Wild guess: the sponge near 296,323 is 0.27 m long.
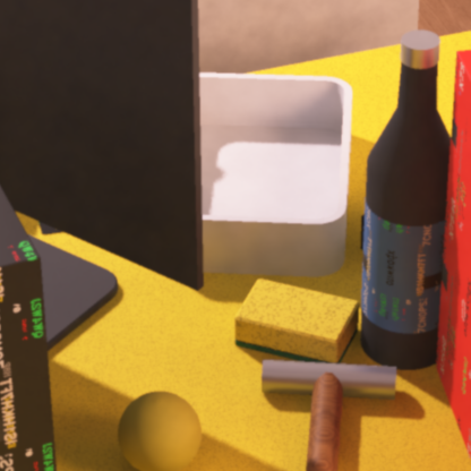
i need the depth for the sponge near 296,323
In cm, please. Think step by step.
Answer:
True size ~ 9.9 cm
Edge pixels: (239, 310), (353, 336)
Apparent size = sqrt((353 - 239)**2 + (336 - 310)**2) = 117 px
Focal length ~ 2110 px
Distance = focal length * true size / apparent size = 2110 * 9.9 / 117 = 178.5 cm
